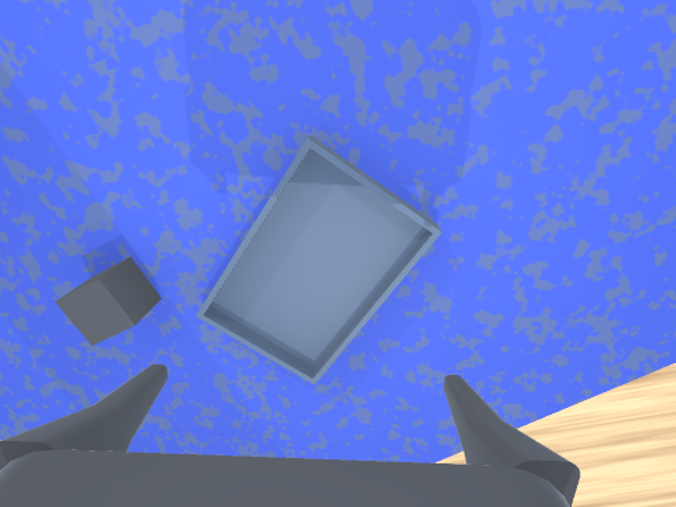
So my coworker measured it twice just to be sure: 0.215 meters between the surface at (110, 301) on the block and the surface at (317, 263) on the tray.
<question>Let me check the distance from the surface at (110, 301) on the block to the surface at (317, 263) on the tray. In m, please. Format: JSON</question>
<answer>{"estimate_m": 0.215}</answer>
